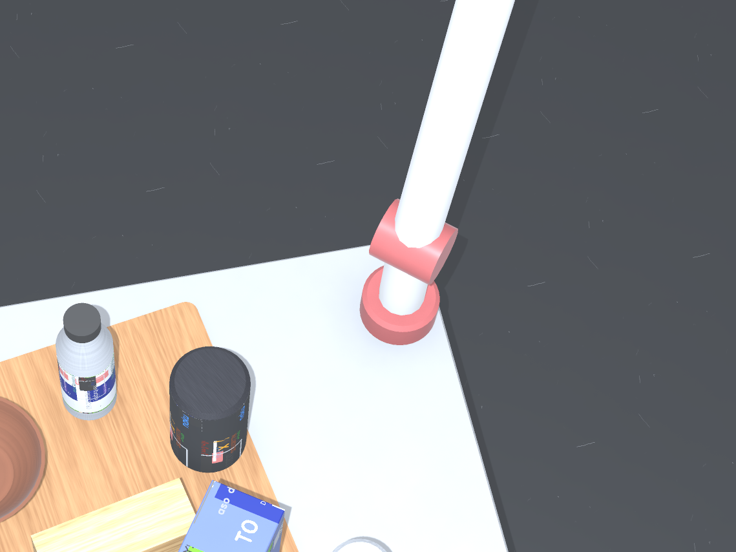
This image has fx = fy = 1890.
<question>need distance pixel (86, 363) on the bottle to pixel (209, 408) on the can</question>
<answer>0.4 feet</answer>
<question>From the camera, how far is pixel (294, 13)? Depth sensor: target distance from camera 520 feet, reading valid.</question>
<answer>That 520 feet doesn't fit this picture. I'd estimate 8.5 feet.</answer>
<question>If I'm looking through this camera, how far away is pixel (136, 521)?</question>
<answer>5.1 feet</answer>
